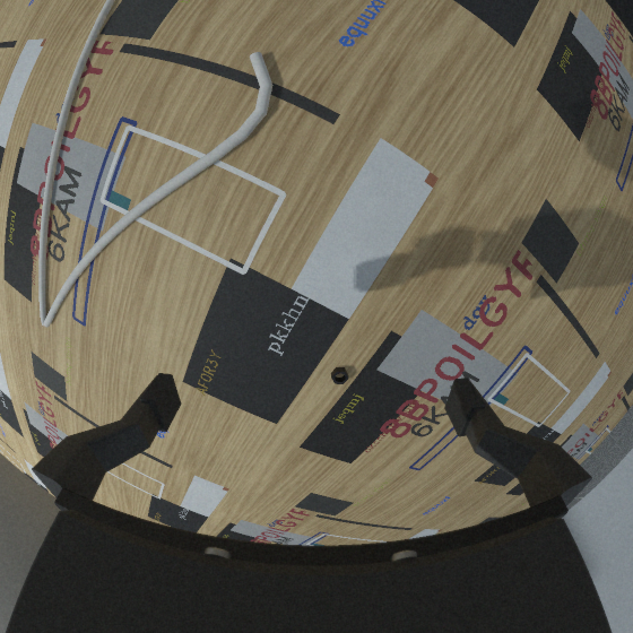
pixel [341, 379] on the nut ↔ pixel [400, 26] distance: 8.5 inches
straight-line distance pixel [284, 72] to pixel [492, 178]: 4.9 inches
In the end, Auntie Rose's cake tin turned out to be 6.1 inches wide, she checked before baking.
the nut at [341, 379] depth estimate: 7 inches
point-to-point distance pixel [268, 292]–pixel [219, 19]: 6.5 inches
